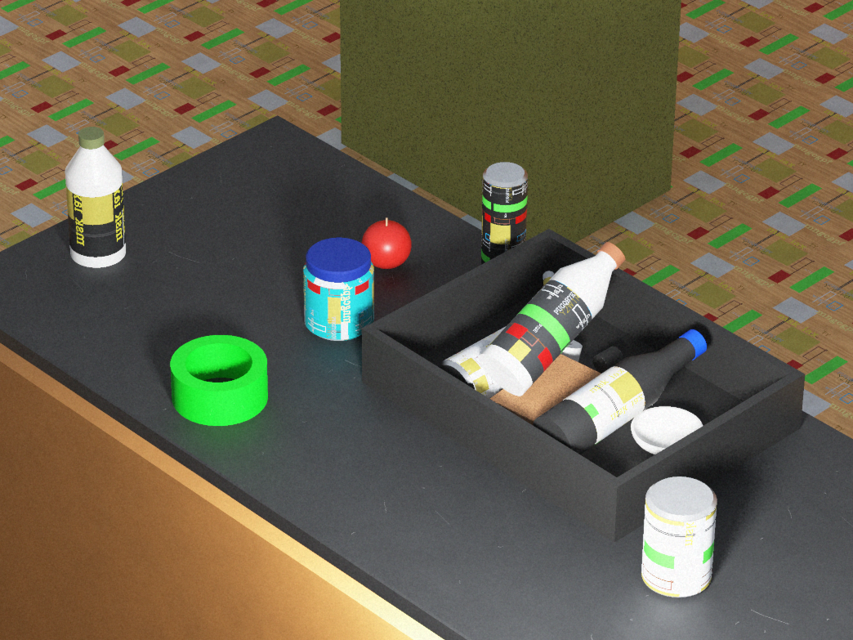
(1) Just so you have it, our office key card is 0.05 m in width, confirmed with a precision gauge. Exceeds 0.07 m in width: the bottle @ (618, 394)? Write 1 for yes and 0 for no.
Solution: 0
